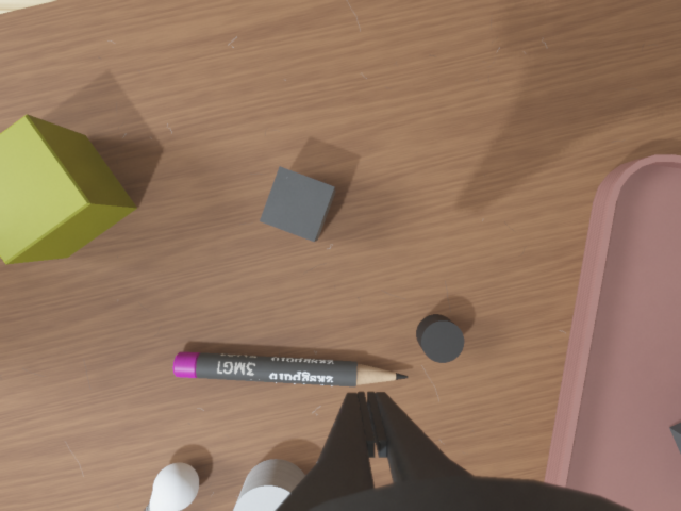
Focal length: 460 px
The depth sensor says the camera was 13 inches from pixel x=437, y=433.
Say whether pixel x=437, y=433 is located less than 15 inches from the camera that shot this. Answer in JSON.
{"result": true}
